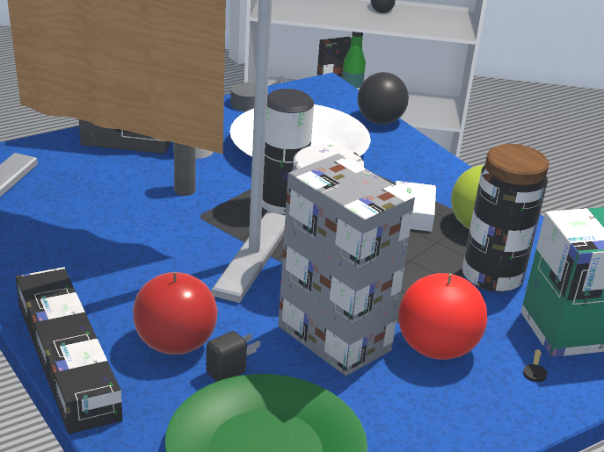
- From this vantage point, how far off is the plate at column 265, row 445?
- 86 centimeters
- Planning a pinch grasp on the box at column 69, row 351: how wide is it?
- 5.2 centimeters
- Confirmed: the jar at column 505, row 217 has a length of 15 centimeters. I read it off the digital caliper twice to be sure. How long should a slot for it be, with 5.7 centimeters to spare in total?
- 20.7 centimeters
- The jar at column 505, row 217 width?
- 6.3 centimeters
